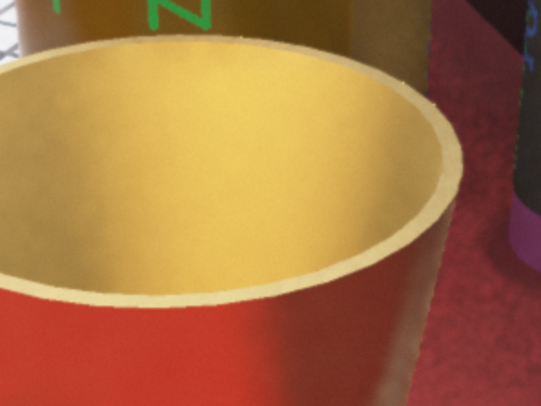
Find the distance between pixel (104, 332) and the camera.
about 21cm
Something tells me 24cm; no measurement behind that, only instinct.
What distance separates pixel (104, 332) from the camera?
about 21cm
